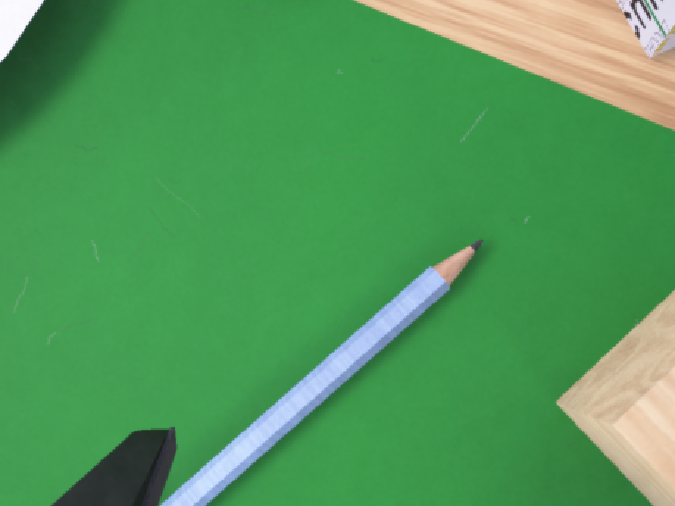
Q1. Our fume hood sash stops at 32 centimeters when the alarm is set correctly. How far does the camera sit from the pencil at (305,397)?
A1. The z-distance from the camera to the pencil at (305,397) is 19 centimeters.

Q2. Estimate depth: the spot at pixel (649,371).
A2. In camera coordinates, the spot at pixel (649,371) has a depth of 14 centimeters.

